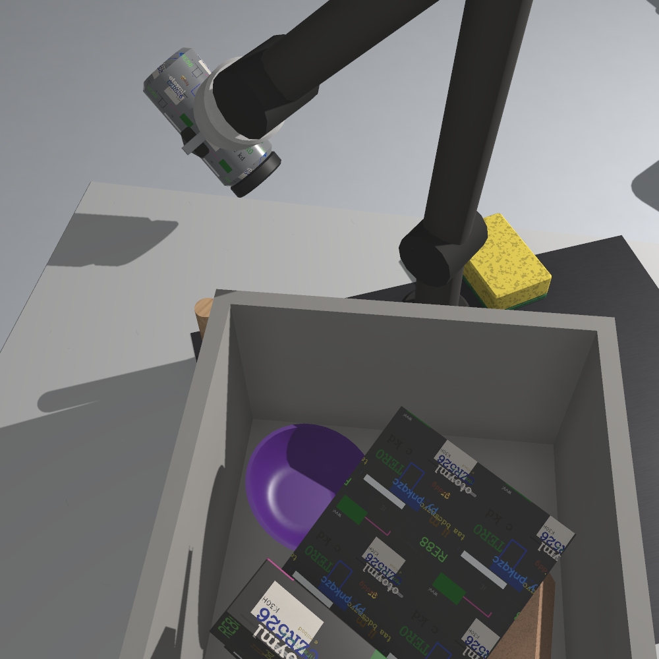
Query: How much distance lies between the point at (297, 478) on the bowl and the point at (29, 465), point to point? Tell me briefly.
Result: The distance is about 26.4 centimeters.
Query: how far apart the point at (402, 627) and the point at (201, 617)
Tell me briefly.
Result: approx 17.9 centimeters
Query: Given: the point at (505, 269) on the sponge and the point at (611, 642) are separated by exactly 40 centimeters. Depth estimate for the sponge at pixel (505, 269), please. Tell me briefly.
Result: The depth is 80.3 centimeters.
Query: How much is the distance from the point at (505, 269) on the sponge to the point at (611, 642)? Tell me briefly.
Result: It comes to 40 centimeters.
